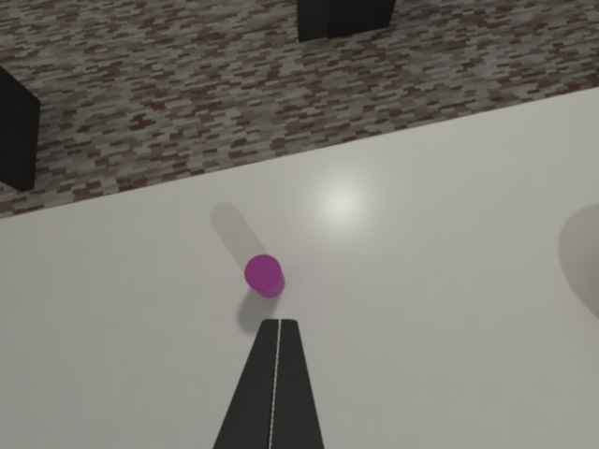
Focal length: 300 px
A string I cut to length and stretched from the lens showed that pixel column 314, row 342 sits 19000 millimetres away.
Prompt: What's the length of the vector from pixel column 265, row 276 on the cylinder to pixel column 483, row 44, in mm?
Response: About 1861 millimetres.

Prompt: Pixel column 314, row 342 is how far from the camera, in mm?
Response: About 255 millimetres, going by the photo. Is 19000 millimetres a typo?

